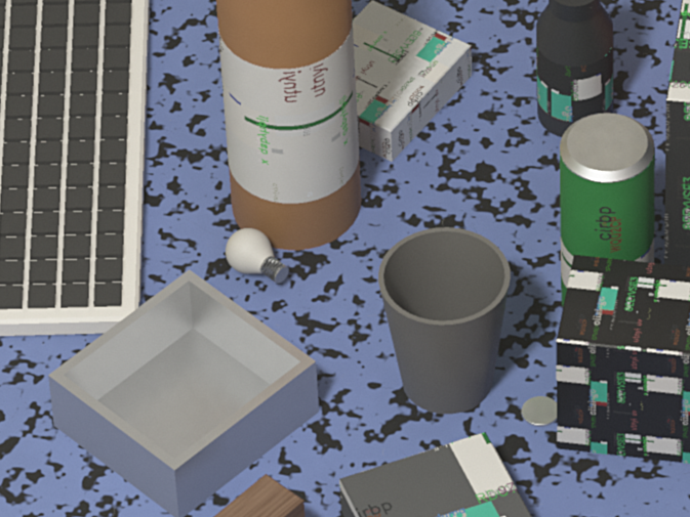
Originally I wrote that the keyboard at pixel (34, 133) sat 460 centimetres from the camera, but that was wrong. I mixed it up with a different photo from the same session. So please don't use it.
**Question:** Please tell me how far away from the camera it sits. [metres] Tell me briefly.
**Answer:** Close to 3.27 metres.

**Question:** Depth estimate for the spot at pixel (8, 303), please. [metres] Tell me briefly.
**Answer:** The spot at pixel (8, 303) sits about 3.18 metres away.

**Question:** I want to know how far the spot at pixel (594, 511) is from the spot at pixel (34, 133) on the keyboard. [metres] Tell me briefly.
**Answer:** Around 0.43 metres.

